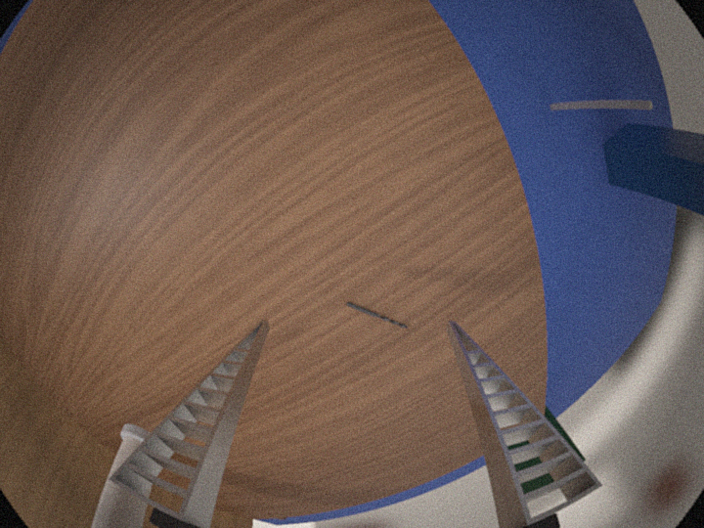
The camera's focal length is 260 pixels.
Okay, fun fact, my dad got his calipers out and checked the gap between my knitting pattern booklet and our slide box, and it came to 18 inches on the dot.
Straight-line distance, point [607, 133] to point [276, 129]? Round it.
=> 93 inches.
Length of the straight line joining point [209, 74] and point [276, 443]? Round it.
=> 16 inches.
